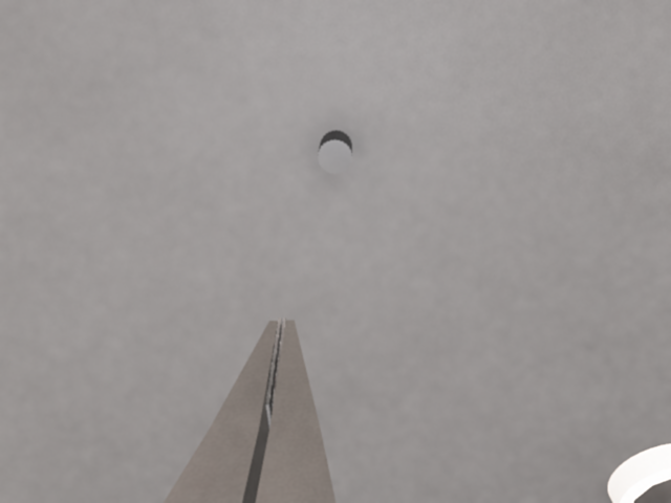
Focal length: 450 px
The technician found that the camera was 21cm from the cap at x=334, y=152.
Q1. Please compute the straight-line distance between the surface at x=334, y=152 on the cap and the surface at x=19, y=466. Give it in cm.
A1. 37.6 cm

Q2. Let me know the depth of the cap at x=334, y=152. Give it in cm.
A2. 21 cm

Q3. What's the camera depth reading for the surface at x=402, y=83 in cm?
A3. 21 cm

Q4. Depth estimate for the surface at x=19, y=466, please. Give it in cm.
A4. 36.7 cm

